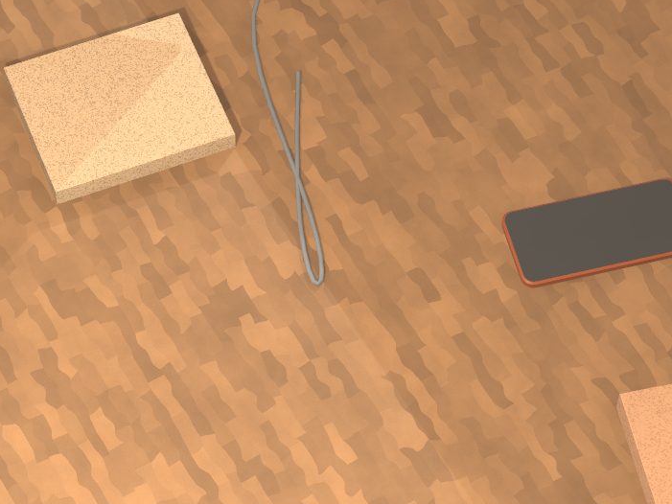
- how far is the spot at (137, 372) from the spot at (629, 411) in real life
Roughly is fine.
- Approx. 0.4 meters
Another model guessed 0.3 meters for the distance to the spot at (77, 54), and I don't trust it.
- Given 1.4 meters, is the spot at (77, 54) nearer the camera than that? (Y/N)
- N
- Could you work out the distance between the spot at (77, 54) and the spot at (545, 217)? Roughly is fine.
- Approx. 0.4 meters
